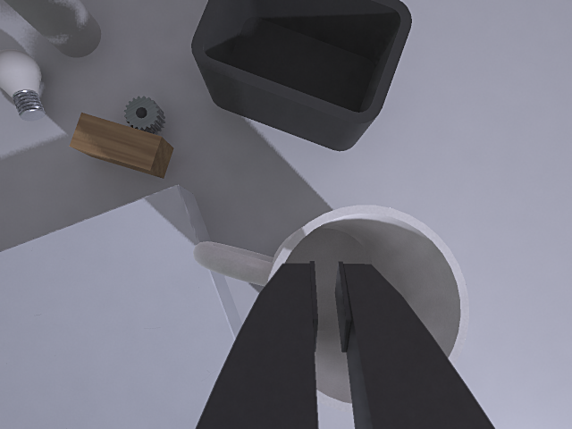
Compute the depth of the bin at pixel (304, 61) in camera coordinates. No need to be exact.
Around 25 centimetres.
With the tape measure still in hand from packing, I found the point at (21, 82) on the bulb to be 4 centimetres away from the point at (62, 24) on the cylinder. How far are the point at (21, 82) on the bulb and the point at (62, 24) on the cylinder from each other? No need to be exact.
4 centimetres.
